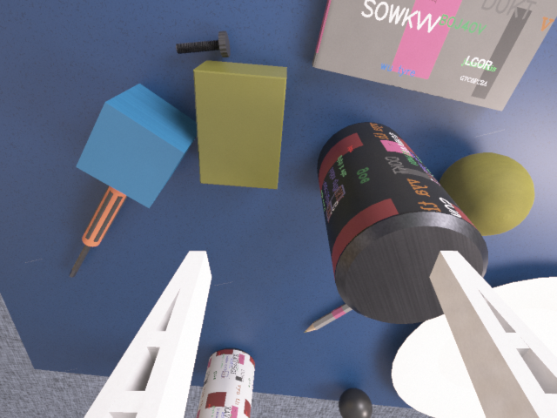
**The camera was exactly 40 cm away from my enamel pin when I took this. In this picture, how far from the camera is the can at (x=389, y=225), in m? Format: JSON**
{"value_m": 0.13}

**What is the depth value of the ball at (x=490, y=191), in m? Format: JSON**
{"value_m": 0.199}

